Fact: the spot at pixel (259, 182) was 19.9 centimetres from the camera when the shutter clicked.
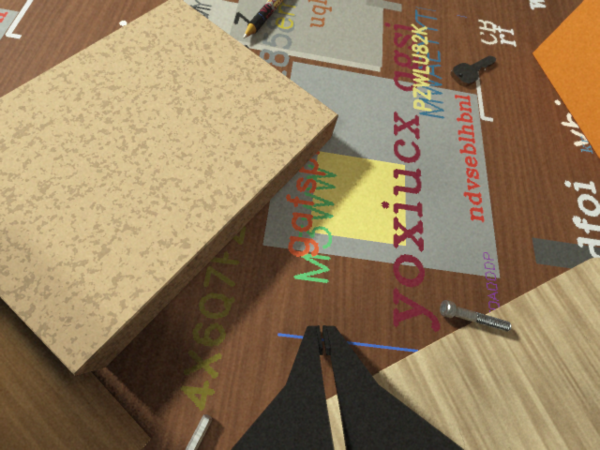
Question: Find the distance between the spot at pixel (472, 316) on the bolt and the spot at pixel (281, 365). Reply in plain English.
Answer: The 3D distance between the spot at pixel (472, 316) on the bolt and the spot at pixel (281, 365) comes to 14.1 centimetres.

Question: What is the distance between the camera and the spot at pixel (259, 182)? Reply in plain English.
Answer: Measured from the camera, the spot at pixel (259, 182) is 19.9 centimetres away.

